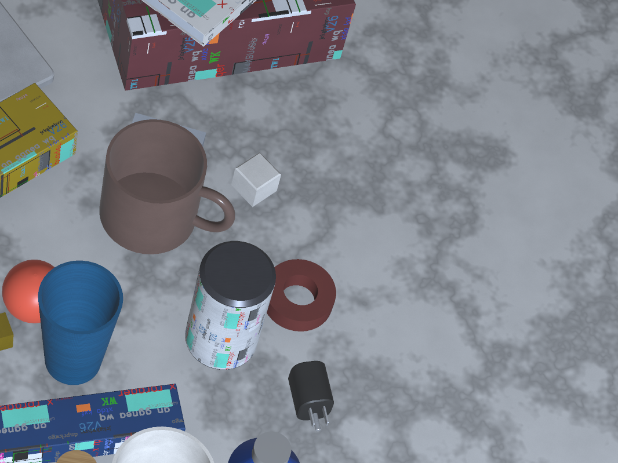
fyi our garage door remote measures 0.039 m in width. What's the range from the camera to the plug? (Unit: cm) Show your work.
Real size ≈ 3.4 cm
Endpoints: (293, 400), (331, 391)
Size in the image = sqrt((331 - 293)^2 + (400 - 391)^2) = 39 px
Focal length ≈ 1890 px
Depth = focal length * real size / size in the image = 1890 * 3.4 / 39 = 164.8 cm
